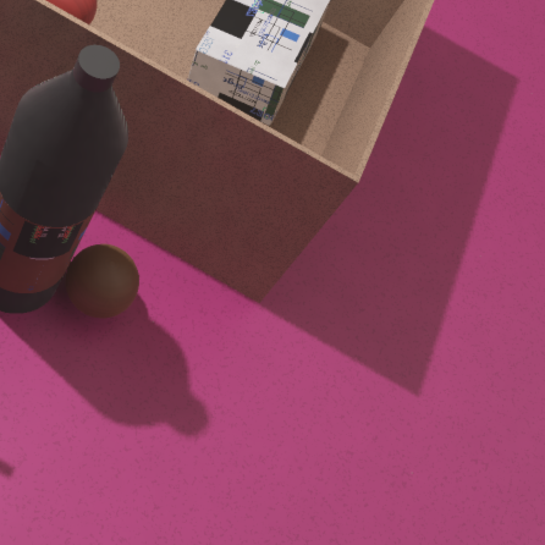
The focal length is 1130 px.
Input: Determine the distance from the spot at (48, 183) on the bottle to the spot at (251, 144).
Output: Looks like 0.192m.
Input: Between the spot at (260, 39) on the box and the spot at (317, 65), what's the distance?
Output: I get 0.128m.
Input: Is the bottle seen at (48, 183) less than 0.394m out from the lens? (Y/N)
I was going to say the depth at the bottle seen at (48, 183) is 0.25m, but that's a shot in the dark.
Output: N.
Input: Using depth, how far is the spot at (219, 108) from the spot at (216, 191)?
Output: It's about 0.103m.
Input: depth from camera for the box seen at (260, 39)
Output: 1.178m, roughly.
